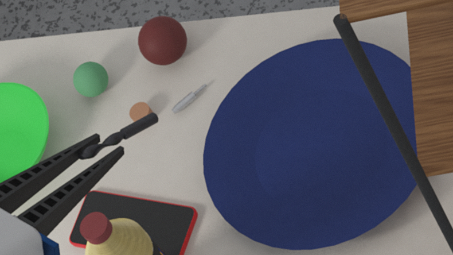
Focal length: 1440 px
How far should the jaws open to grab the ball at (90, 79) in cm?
4 centimeters
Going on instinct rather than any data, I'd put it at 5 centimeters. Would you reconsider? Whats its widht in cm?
4 centimeters
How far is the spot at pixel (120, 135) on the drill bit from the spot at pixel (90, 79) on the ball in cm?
48 centimeters
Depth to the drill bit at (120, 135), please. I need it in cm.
124 centimeters
